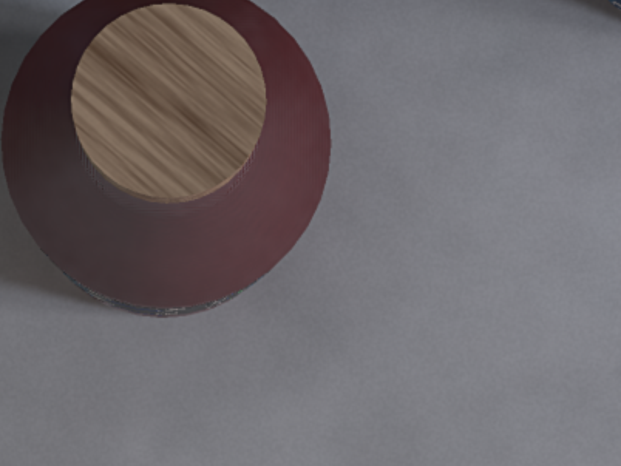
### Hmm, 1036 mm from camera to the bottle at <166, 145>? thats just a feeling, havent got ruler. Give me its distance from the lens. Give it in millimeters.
509

